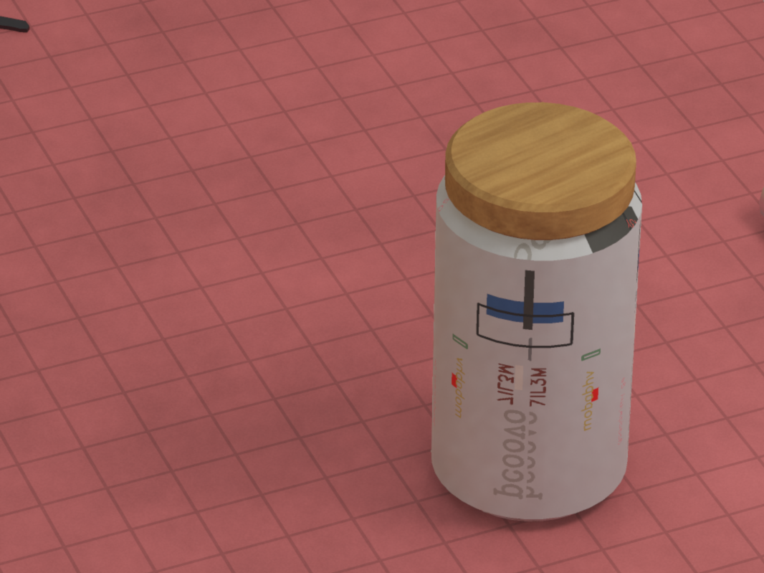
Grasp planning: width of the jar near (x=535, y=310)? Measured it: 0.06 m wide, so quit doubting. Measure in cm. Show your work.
Physical size: about 6.0 cm (from the question)
Answer: 6.0 cm
